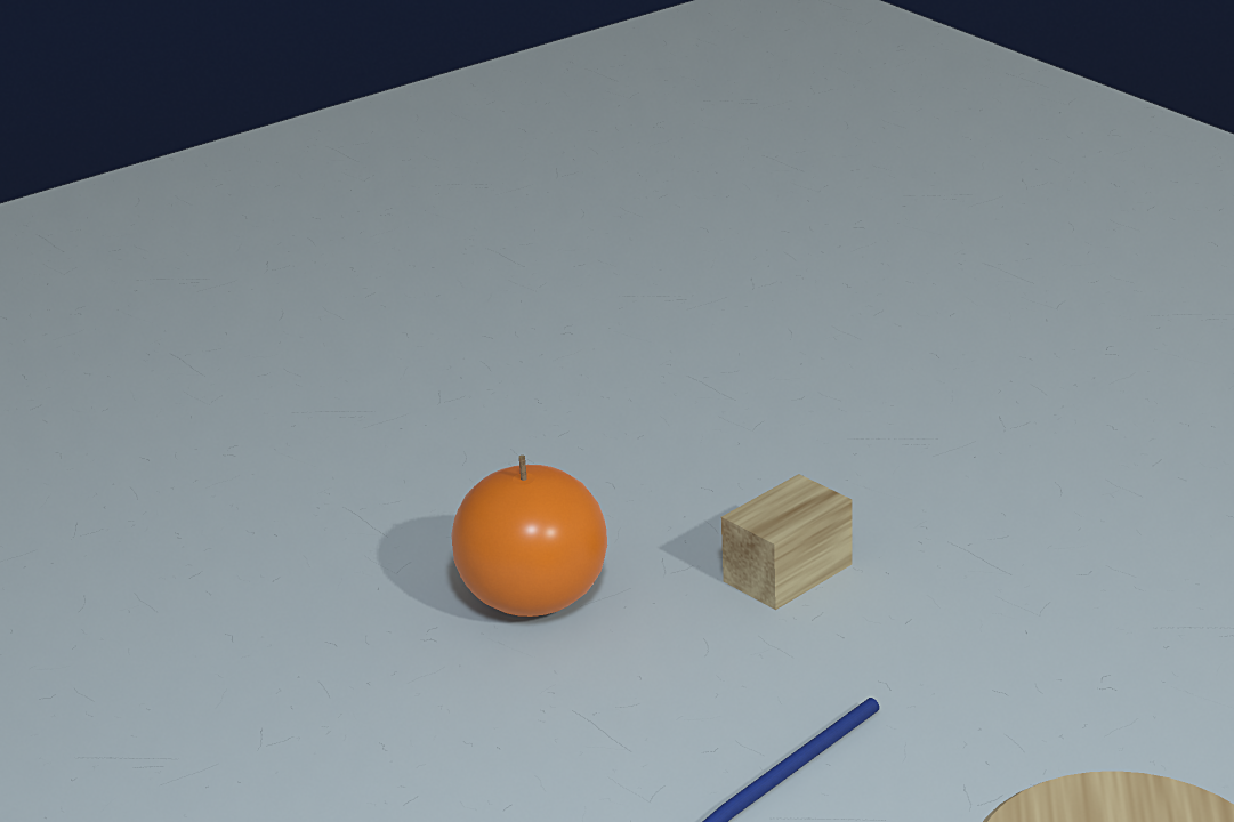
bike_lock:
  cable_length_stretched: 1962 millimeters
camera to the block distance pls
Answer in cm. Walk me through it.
Actual size: about 5.9 cm
Endpoints: (724, 576), (851, 505)
Size in the image = sqrt((851 - 724)^2 + (576 - 505)^2) = 145 px
Focal length: about 2190 px
Depth = focal length * actual size / size in the image = 2190 * 5.9 / 145 = 89.1 cm
